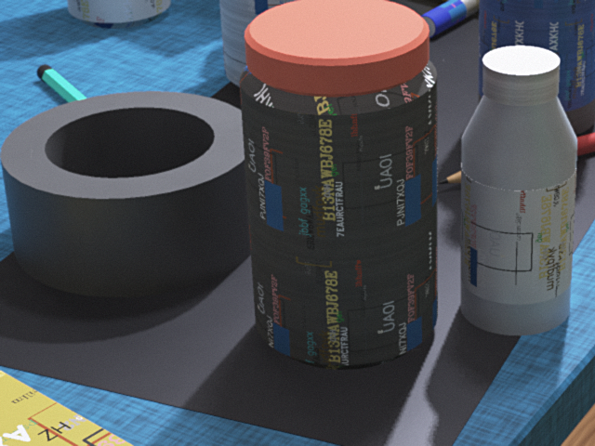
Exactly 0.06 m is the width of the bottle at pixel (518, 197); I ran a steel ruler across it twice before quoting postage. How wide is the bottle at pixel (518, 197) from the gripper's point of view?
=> 0.06 m
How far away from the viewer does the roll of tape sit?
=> around 0.87 m
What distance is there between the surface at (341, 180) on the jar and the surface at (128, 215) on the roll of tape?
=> around 0.16 m
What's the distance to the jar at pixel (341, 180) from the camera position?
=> around 0.76 m
